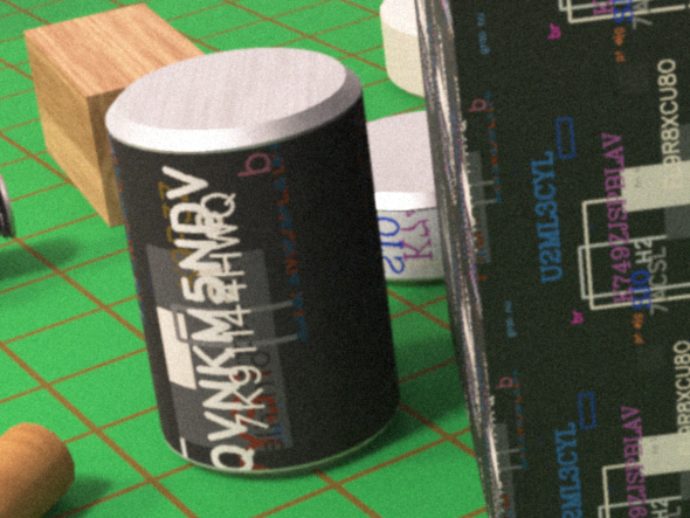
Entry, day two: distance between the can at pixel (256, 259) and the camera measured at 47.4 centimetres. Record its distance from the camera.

47.4 centimetres

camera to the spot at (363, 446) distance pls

50.6 centimetres

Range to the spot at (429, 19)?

44.7 centimetres

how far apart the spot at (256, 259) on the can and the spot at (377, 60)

31.2 centimetres

